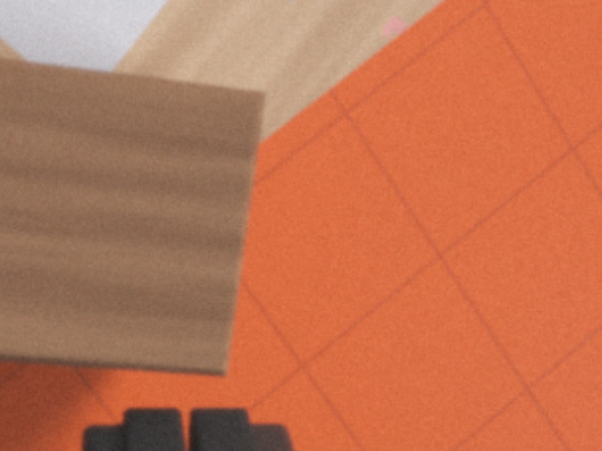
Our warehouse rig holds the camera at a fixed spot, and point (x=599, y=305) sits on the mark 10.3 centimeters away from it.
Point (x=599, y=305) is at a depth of 10.3 centimeters.
